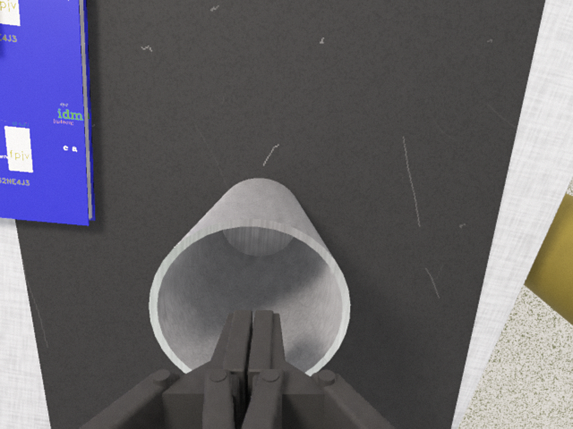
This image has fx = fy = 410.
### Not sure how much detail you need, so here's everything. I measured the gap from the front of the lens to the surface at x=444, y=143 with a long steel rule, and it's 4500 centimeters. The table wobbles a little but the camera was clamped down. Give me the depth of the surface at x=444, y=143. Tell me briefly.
Roughly 25.3 centimeters. The 4500 centimeters figure must have the wrong number or unit.

